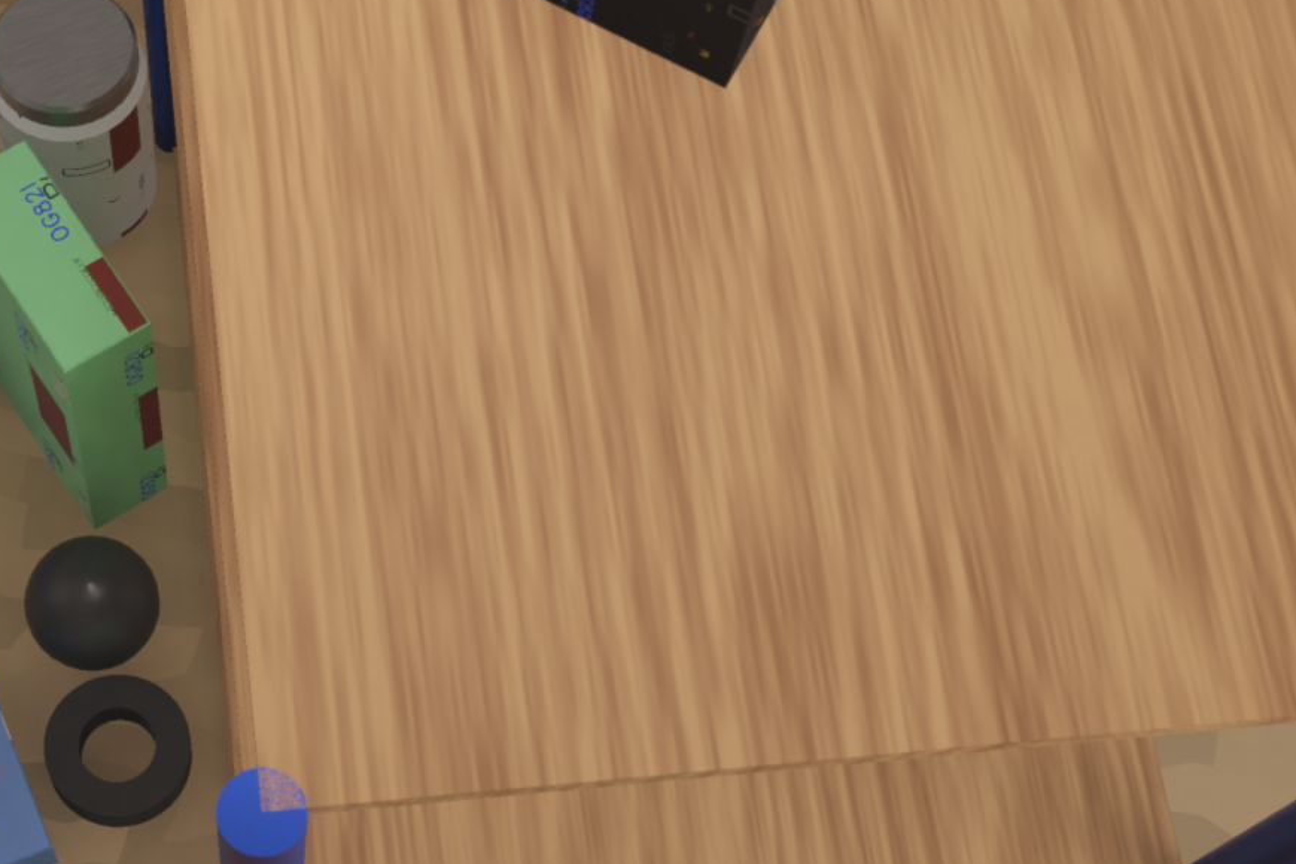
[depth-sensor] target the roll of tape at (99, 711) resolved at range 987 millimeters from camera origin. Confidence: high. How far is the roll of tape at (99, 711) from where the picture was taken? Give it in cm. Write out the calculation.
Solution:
Distance ≈ 98.7 cm (your figure)
No estimate is needed, so the answer is 98.7 cm.
